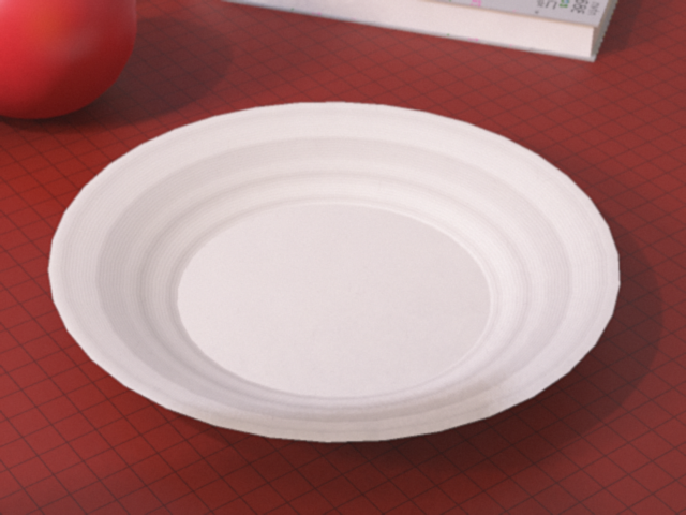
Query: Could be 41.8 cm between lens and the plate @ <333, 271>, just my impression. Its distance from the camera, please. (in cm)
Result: About 49.7 centimetres.
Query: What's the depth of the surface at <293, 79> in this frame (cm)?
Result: About 60.1 centimetres.
